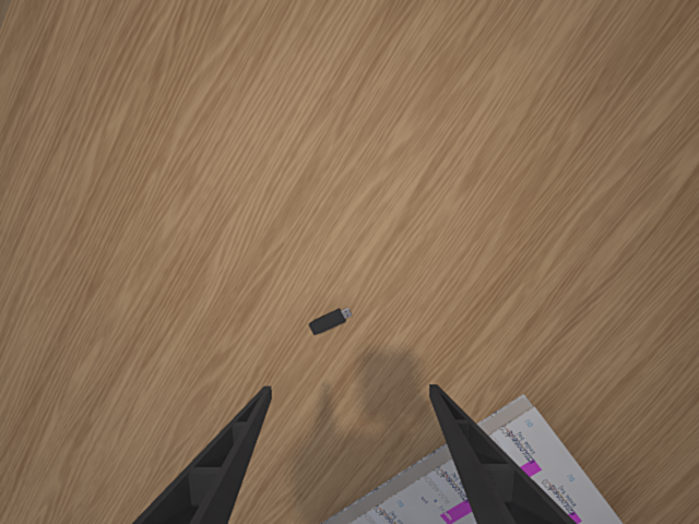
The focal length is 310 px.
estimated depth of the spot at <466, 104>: 24 centimetres.
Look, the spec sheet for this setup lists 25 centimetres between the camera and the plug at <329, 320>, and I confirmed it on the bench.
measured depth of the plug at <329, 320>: 25 centimetres.
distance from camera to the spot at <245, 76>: 22 centimetres.
